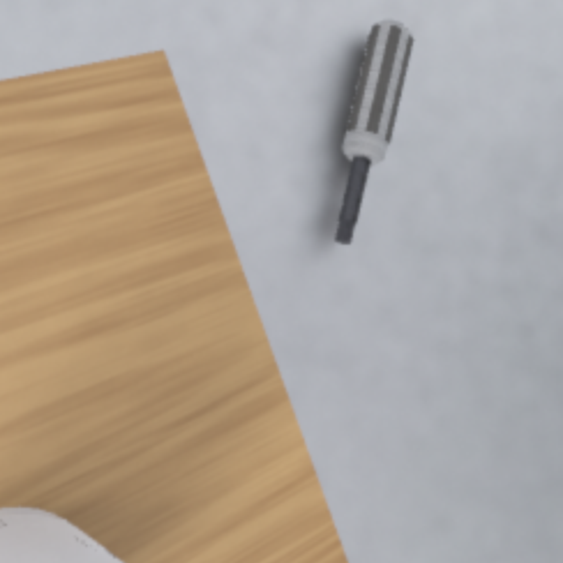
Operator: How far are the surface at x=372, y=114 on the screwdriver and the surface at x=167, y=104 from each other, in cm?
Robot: The vector from the surface at x=372, y=114 on the screwdriver to the surface at x=167, y=104 has a length of 9.5 centimeters.
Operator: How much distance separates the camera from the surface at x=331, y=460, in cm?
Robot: Seen from the camera, the surface at x=331, y=460 lies at a depth of 37.3 centimeters.
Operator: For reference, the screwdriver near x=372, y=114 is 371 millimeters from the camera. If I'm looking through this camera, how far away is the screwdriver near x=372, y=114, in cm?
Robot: The camera is separated from the screwdriver near x=372, y=114 by 37.1 centimeters.
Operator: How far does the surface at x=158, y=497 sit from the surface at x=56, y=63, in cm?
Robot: Measured in 3D, the distance from the surface at x=56, y=63 to the surface at x=158, y=497 is 17.8 centimeters.
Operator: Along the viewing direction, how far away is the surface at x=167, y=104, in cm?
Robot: The depth of the surface at x=167, y=104 is 34.4 centimeters.
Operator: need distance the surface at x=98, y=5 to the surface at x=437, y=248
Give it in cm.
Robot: The surface at x=98, y=5 and the surface at x=437, y=248 are 19.7 centimeters apart.
